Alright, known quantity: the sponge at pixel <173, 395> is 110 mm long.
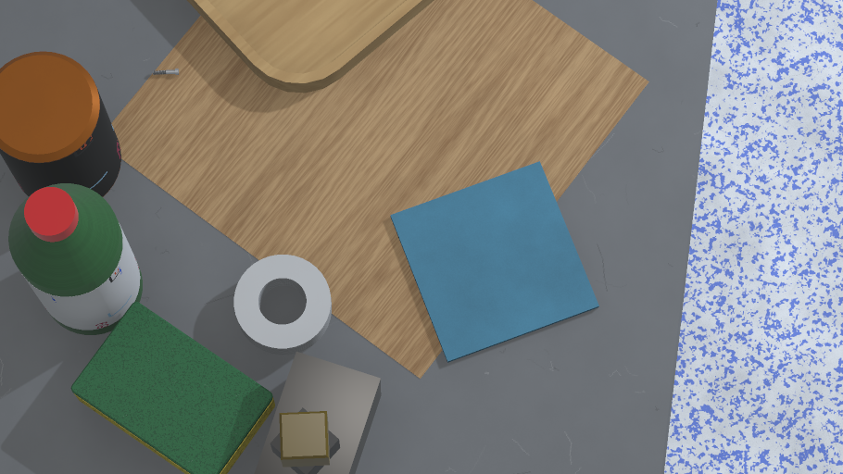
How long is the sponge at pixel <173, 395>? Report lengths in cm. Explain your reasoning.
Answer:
True size = 11.0 cm (your figure)
So the length is 11.0 cm.
